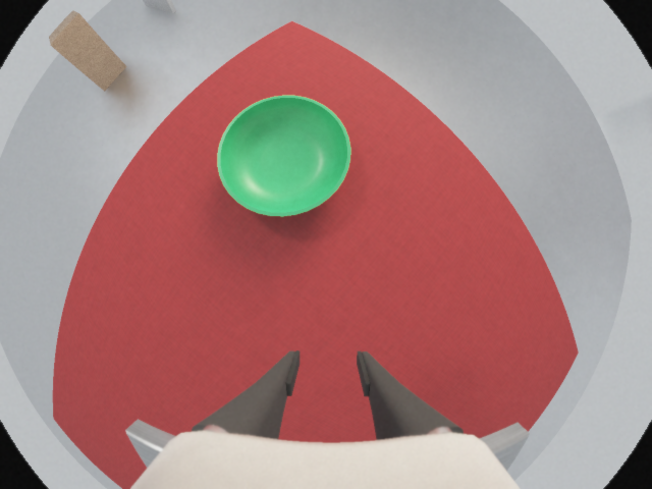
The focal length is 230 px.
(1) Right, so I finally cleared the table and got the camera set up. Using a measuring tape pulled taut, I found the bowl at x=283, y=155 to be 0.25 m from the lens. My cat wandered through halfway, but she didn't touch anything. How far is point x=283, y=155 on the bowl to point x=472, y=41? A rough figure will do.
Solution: Approximately 2.66 m.
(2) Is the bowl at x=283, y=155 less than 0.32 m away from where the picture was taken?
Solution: Yes.
